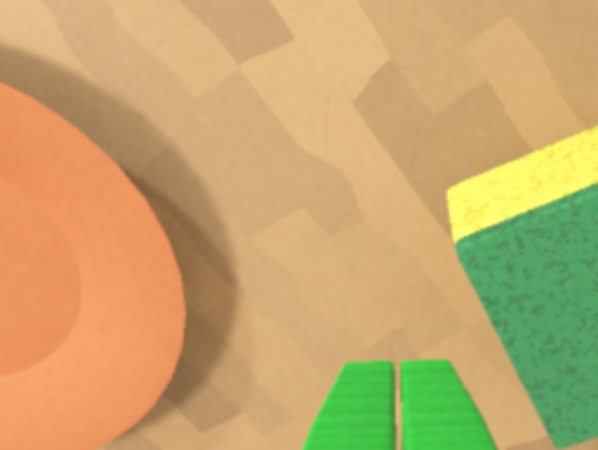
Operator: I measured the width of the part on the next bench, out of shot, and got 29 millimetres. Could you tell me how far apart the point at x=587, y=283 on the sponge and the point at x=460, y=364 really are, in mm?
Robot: 79
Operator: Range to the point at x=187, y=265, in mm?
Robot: 303
